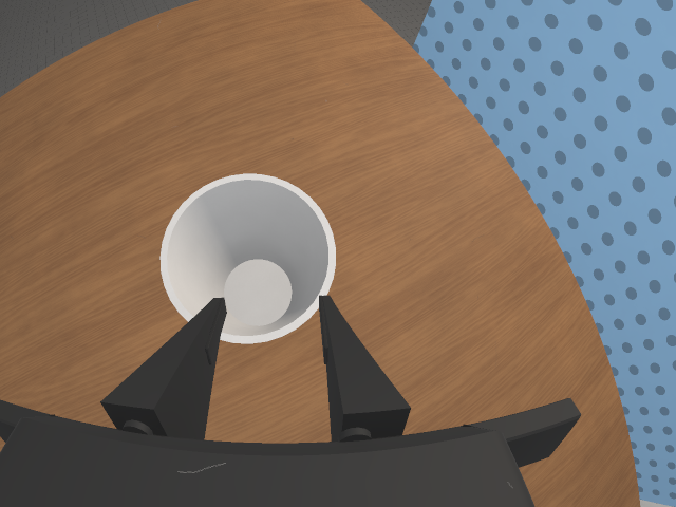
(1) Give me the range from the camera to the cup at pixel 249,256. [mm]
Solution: 212
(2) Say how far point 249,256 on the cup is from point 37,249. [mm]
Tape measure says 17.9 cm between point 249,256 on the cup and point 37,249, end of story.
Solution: 179
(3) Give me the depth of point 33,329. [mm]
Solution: 174
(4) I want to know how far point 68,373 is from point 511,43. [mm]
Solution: 684
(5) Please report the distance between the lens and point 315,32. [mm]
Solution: 301
